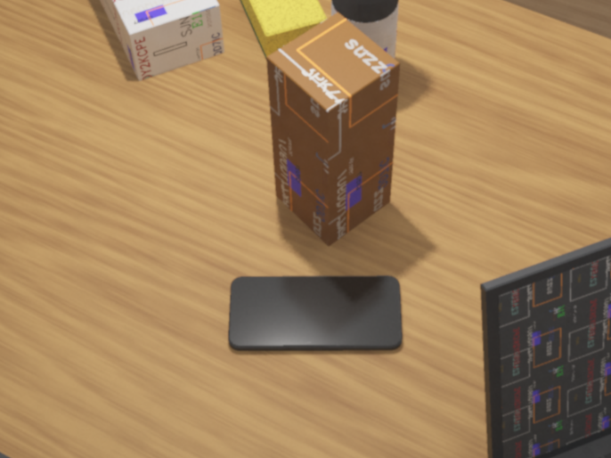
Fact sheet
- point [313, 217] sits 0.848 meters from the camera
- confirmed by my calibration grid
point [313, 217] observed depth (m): 0.848
